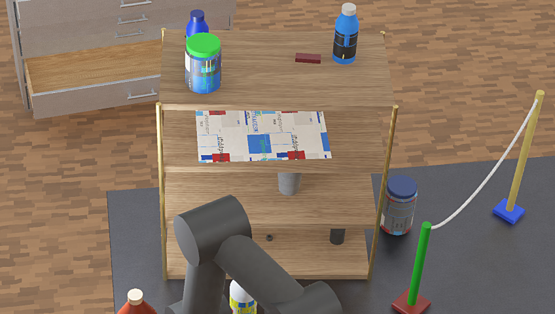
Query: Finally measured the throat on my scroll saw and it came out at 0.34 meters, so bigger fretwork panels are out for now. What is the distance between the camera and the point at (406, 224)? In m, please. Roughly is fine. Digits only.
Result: 2.8
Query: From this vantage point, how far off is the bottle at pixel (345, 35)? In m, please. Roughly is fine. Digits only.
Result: 2.4
